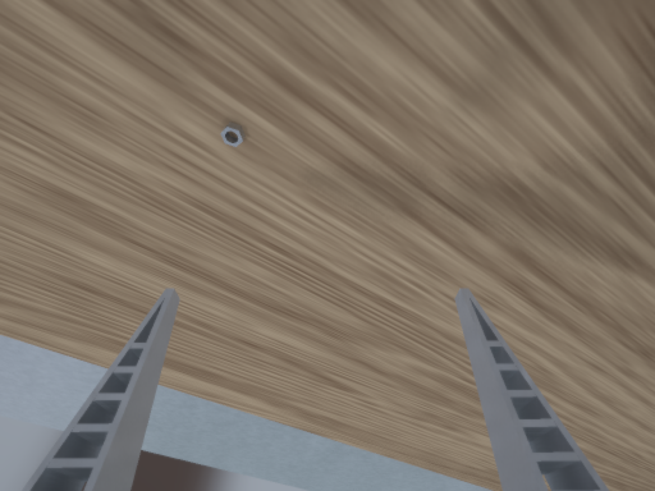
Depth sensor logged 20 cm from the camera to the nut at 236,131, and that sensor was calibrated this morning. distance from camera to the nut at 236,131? 20 cm
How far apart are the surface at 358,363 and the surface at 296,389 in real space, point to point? roughly 12.3 cm
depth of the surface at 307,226 roughly 25.8 cm
